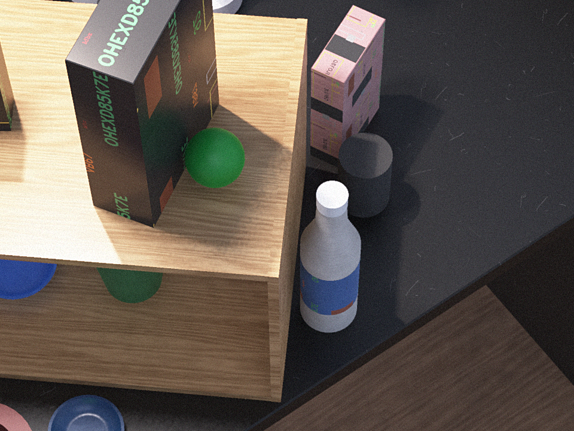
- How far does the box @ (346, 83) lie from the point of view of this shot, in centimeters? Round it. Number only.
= 181
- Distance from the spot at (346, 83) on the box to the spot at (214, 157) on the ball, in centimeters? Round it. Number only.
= 28
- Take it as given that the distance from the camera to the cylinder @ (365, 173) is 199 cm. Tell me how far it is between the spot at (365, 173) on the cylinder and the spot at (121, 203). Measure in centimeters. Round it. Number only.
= 38
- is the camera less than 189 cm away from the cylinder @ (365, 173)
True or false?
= False.
